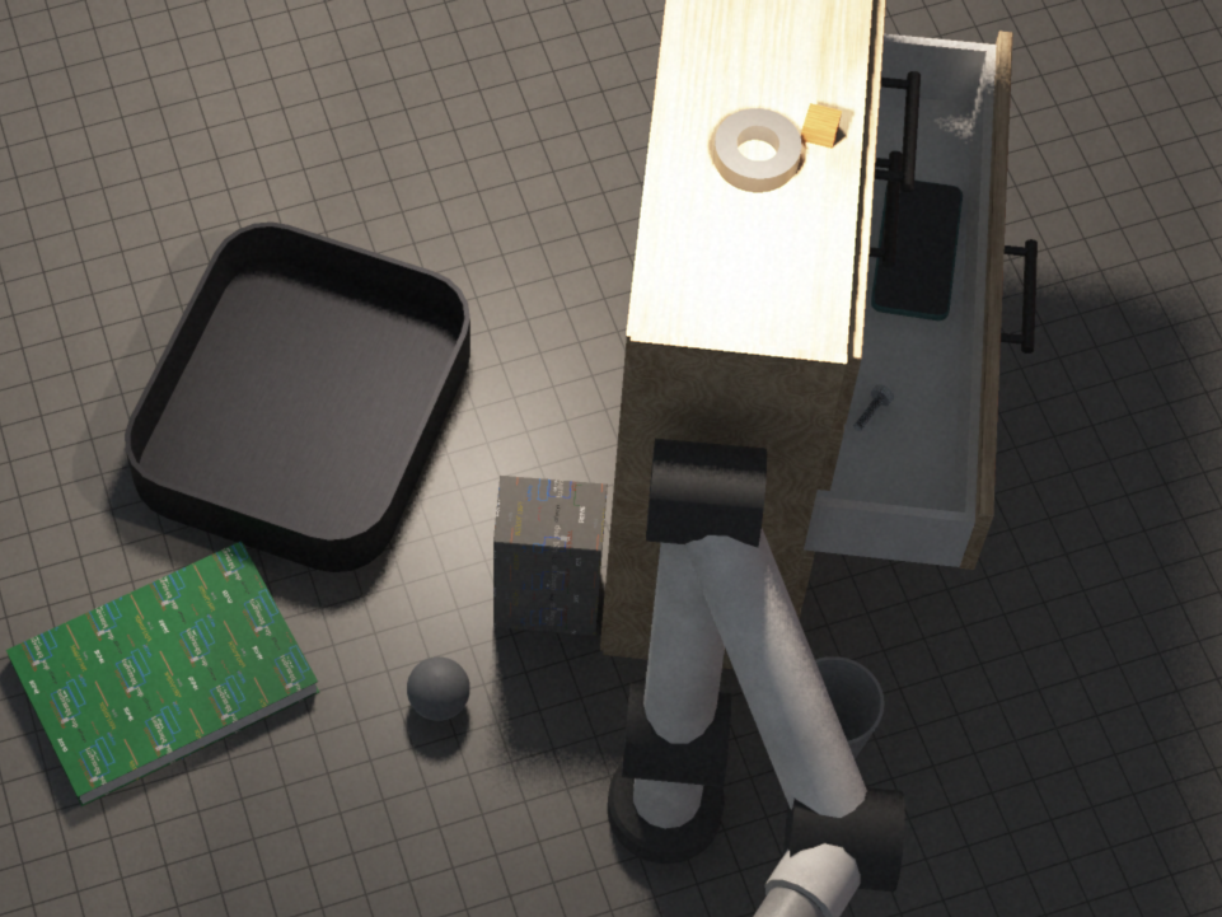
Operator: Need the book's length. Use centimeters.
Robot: 23
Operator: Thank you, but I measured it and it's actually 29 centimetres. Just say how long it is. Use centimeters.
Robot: 29
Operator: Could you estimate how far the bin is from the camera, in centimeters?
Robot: 310
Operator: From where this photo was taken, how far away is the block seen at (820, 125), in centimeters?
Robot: 244
